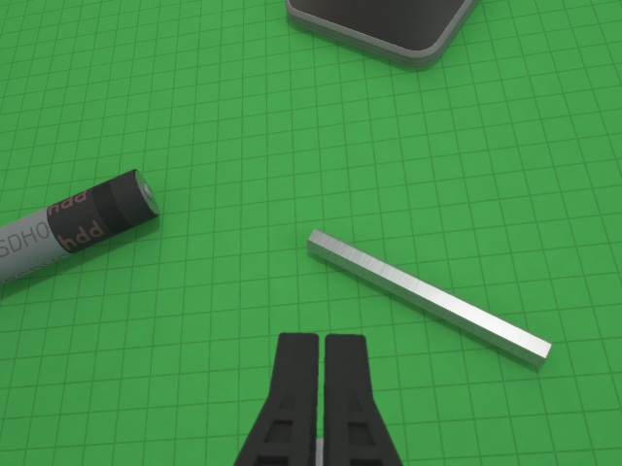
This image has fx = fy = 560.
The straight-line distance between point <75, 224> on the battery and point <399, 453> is 12.4 centimeters.
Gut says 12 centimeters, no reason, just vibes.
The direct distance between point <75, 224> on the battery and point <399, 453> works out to 12.4 centimeters.
